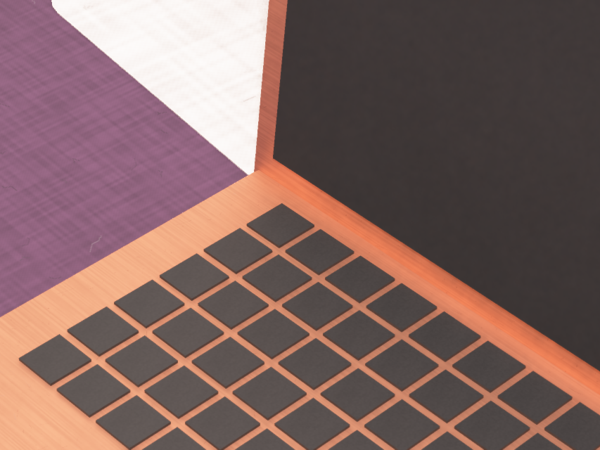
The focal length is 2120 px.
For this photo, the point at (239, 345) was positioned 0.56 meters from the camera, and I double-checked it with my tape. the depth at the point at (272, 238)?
0.59 meters from the camera.

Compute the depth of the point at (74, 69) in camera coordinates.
The depth is 0.68 meters.

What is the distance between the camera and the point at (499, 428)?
0.54 meters from the camera.

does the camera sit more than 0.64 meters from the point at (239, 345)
no

